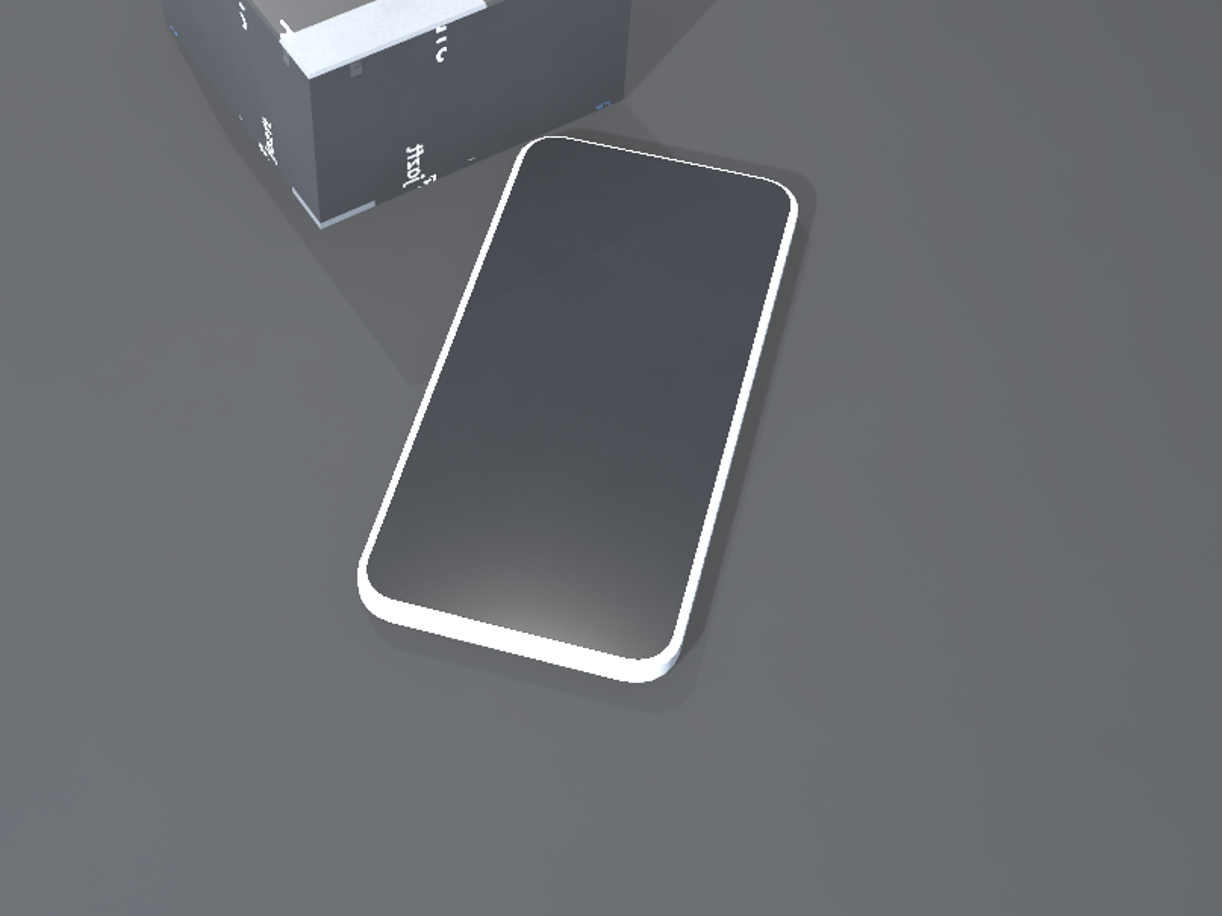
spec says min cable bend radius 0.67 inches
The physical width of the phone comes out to 3 inches.
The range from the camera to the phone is 20.3 inches.
